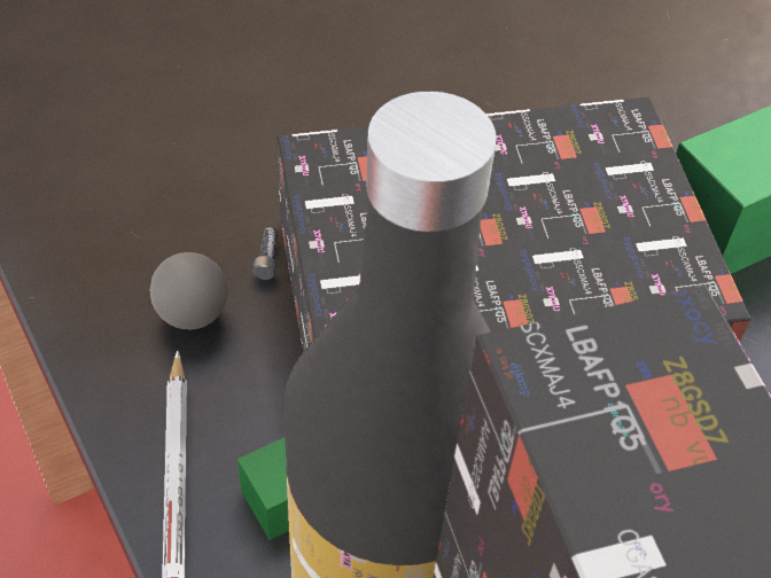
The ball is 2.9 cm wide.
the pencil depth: 42.2 cm.
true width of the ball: 2.9 cm.
